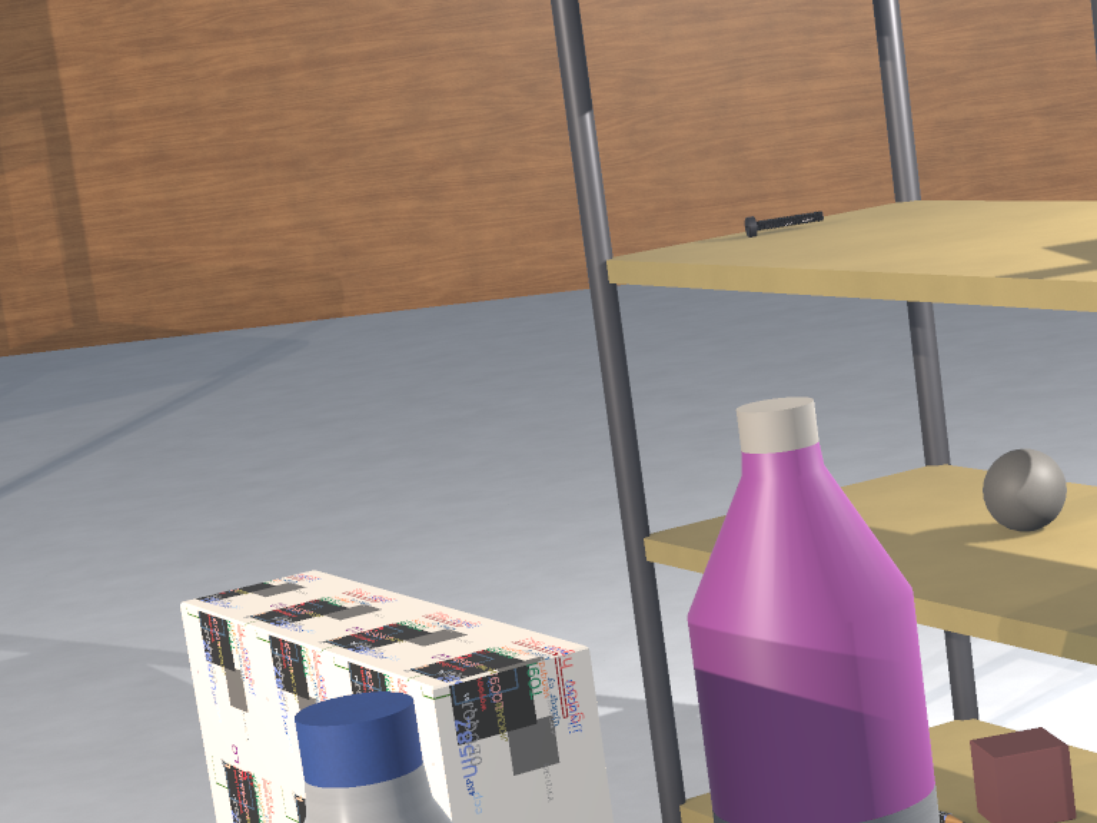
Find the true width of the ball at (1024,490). 4.2 centimetres
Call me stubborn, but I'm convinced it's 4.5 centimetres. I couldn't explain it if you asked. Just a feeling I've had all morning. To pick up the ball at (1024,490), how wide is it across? 4.2 centimetres
